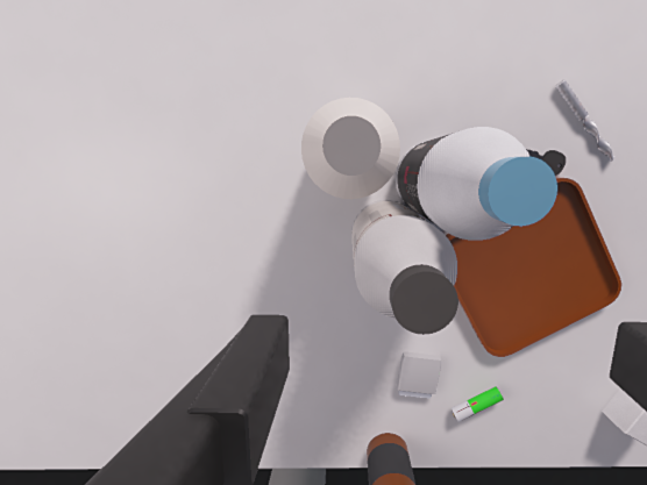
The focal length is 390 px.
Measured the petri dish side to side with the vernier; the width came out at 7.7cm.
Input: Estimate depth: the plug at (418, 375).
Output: The plug at (418, 375) sits 36.9cm from the camera.
